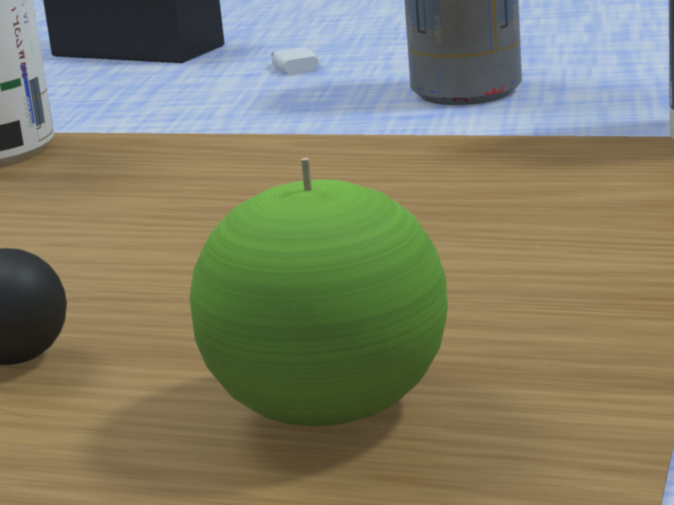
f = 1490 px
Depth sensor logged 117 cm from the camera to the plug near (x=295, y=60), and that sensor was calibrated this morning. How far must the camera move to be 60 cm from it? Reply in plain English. Going by the figure you gave, it's 57 cm.
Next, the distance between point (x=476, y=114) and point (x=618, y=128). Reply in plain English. It comes to 11 cm.
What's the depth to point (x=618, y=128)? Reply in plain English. The camera is 96 cm from point (x=618, y=128).
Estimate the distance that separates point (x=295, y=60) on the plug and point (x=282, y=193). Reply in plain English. Straight line: 60 cm.
